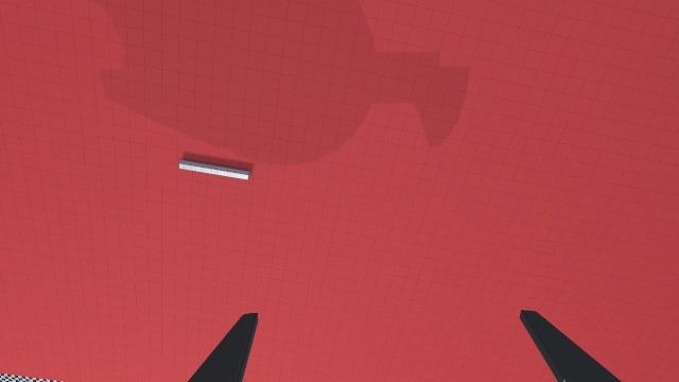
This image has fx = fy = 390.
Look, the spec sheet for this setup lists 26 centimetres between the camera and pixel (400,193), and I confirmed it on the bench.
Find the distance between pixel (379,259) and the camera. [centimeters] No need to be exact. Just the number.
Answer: 28
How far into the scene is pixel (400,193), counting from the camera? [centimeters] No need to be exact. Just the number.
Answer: 26
